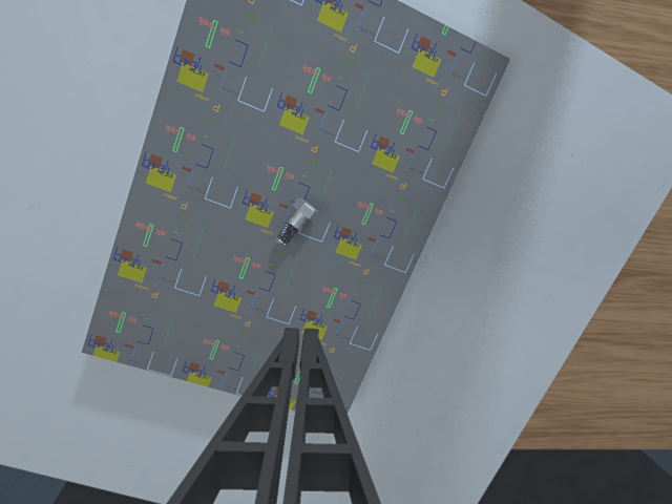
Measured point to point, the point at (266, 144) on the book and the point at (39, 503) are 157.8 cm apart.
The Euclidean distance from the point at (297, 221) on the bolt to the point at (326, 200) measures 2.2 cm.
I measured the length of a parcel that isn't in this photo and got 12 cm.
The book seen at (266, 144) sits 22.2 cm from the camera.
